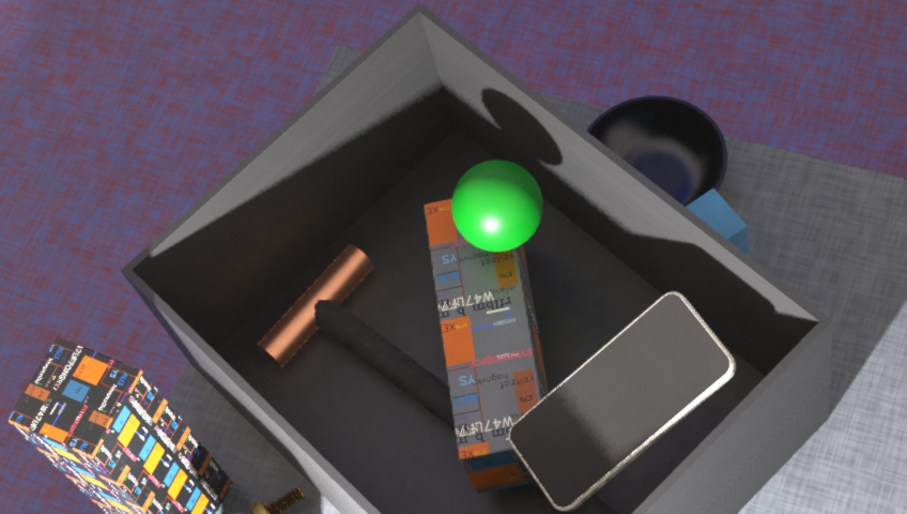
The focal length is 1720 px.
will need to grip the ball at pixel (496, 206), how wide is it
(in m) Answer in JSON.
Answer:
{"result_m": 0.065}
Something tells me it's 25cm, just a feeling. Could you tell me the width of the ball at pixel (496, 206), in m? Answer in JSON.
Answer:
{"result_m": 0.065}
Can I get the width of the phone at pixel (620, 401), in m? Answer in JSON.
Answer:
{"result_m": 0.076}
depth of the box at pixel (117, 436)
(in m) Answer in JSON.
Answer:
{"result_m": 1.139}
